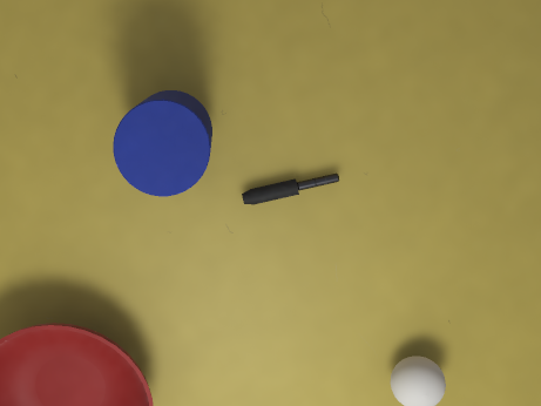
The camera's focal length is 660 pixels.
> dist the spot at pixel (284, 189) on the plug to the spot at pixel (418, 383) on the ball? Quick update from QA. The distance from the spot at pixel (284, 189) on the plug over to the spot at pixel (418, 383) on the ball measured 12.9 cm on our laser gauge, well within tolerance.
12.9 cm.
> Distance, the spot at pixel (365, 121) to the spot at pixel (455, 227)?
7.9 cm.
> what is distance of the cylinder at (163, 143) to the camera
28.9 cm.
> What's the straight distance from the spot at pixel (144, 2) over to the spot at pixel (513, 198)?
22.3 cm.
